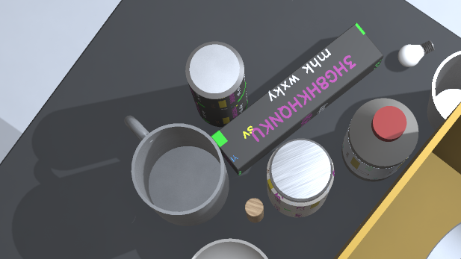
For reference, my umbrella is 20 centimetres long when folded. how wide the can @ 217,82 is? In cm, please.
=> 5
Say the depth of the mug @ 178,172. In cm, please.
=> 96.7
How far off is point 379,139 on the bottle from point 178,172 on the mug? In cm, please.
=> 22.6
